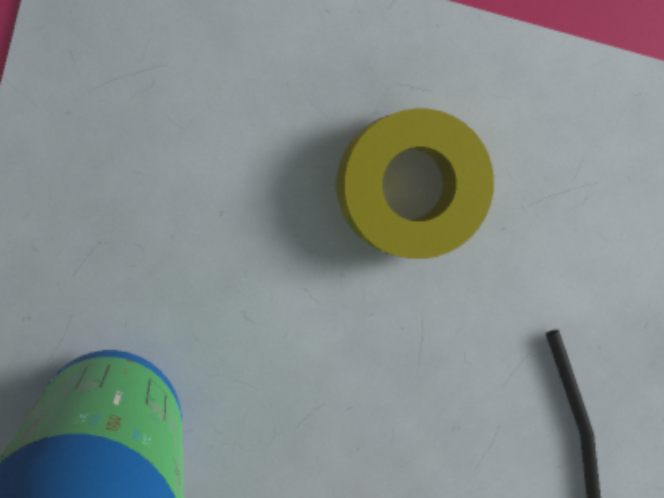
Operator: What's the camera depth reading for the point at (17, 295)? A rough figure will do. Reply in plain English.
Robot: 35 centimeters or so.
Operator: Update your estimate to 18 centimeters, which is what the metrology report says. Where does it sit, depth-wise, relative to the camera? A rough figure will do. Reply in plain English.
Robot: 18 centimeters from the camera.
